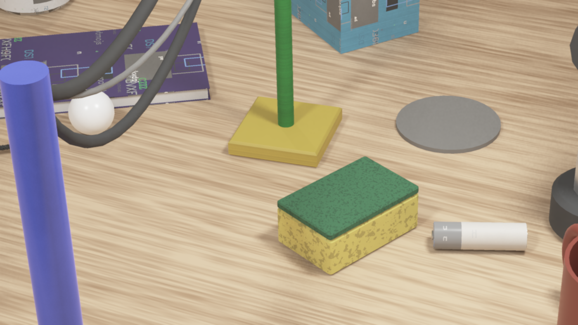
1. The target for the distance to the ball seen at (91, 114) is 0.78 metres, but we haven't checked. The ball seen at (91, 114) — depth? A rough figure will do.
The range from the camera to the ball seen at (91, 114) is 1.17 metres.
